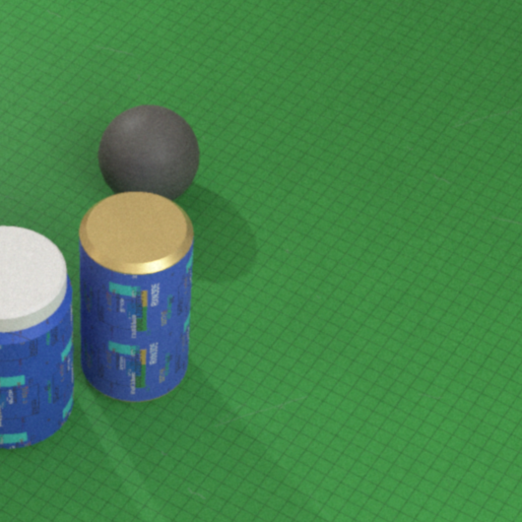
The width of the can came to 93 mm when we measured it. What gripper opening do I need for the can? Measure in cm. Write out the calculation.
Actual size = 9.3 cm (given)
There's nothing to calculate: the width is 9.3 cm.
